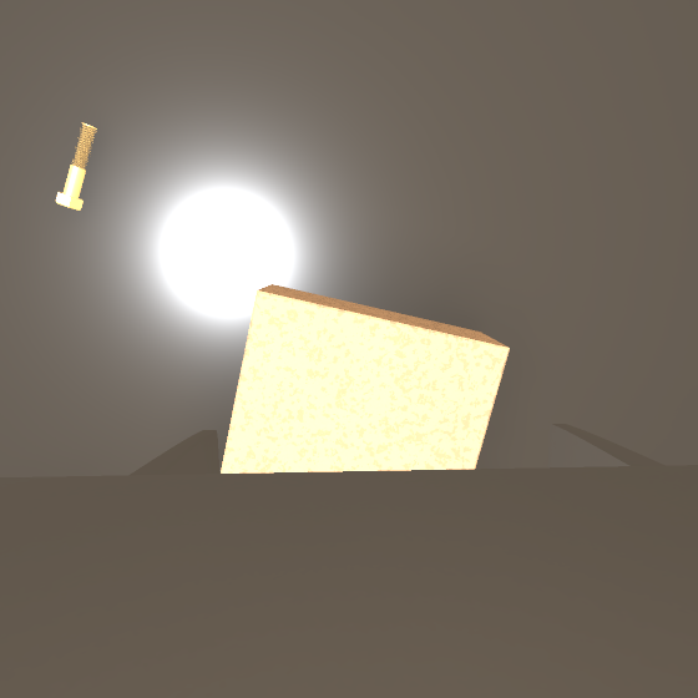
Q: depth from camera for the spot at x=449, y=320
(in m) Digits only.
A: 0.231
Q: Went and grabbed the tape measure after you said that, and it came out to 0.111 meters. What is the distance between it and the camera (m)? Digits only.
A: 0.111
